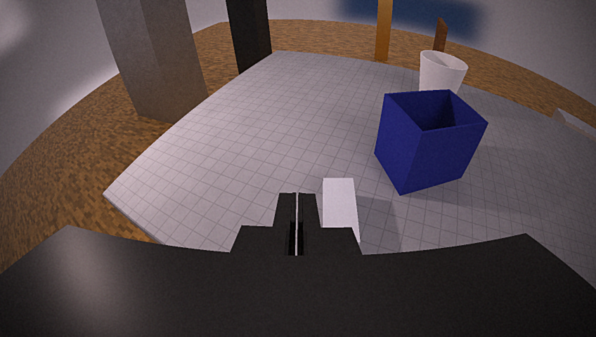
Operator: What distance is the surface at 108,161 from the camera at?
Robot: about 60.1 inches
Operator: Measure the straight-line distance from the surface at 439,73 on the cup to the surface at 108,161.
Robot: about 83.2 inches
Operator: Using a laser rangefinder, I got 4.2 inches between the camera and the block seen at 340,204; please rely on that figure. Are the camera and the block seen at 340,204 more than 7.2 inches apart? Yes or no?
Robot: no
